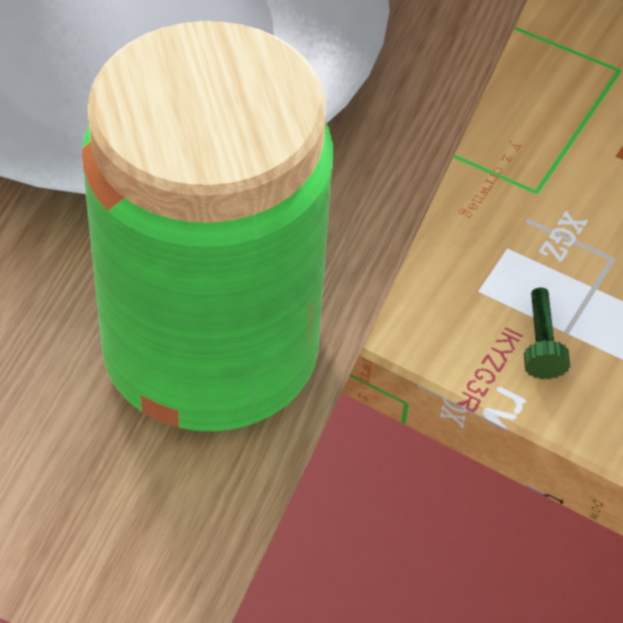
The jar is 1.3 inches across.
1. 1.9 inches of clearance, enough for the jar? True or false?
True
